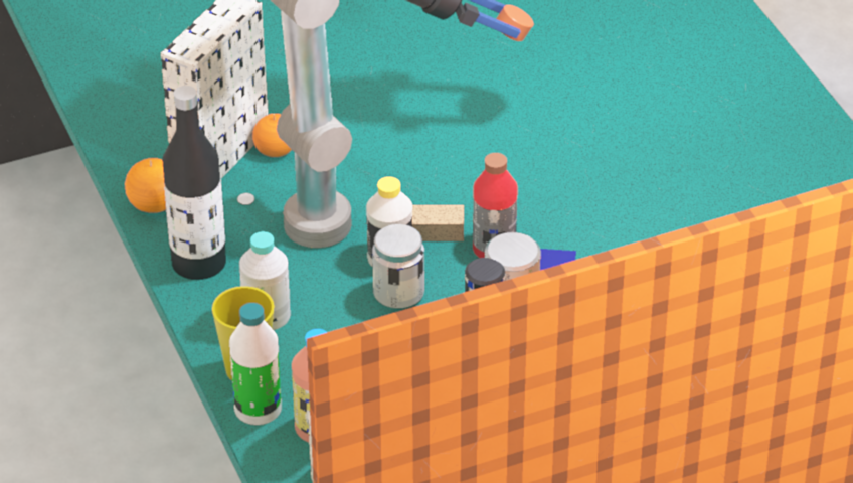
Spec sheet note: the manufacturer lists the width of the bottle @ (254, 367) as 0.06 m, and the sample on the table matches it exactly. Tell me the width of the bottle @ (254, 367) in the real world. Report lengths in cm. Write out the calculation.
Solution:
True size ≈ 6.0 cm (as stated)
Answer: 6.0 cm
